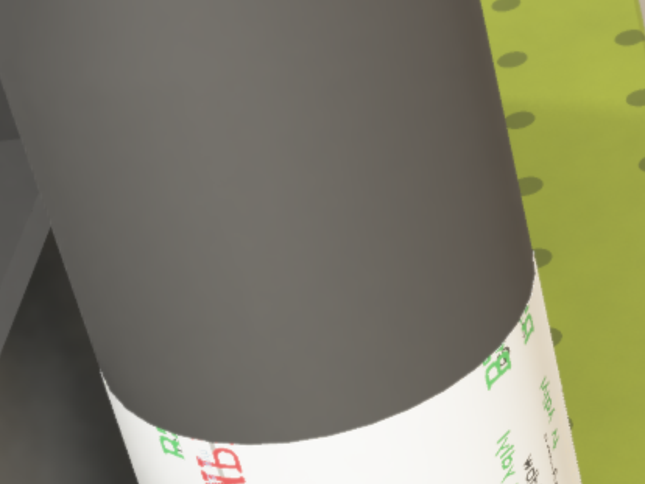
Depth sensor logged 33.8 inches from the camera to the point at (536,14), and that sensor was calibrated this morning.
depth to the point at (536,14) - 33.8 inches
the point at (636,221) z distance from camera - 28.9 inches
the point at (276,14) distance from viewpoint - 15 inches
